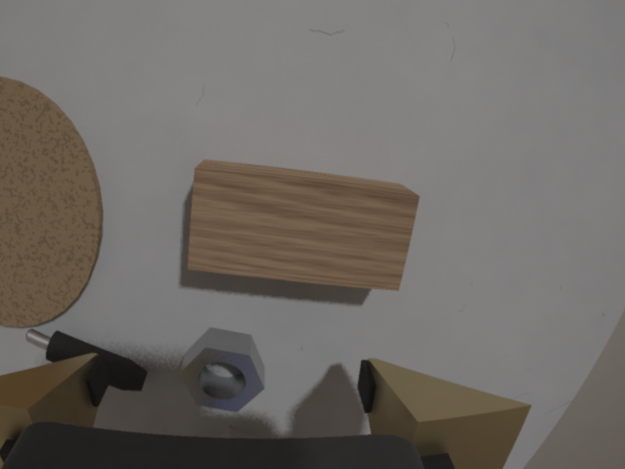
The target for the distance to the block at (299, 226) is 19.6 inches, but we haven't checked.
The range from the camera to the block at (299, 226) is 4.6 inches.
